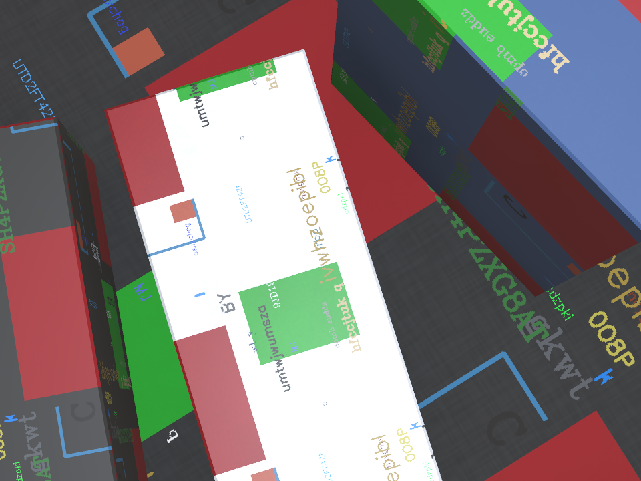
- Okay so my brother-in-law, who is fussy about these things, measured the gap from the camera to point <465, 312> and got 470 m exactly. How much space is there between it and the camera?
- About 466mm, going by the photo. Is 470 m a typo?
